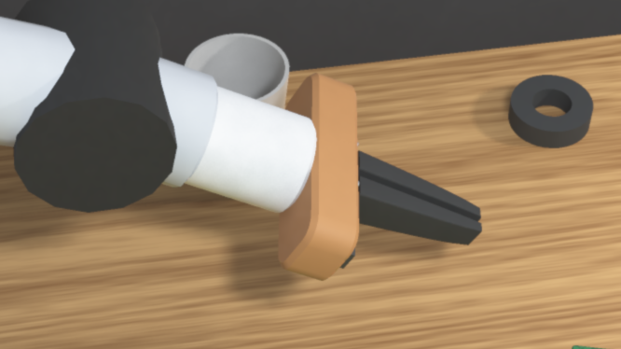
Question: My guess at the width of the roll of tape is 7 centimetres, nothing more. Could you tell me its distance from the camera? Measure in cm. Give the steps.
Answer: True size ≈ 6.4 cm
Edges: (510, 103), (590, 119)
Size in the image = √((590 - 510)² + (119 - 103)²) = 82 px
Focal length ≈ 1400 px
Distance = focal length × true size / size in the image = 1400 × 6.4 / 82 = 109.3 cm
